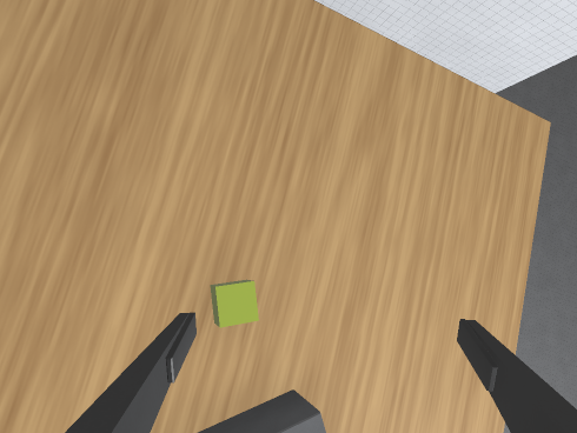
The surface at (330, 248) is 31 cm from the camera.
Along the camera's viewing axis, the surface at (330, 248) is 31 cm out.
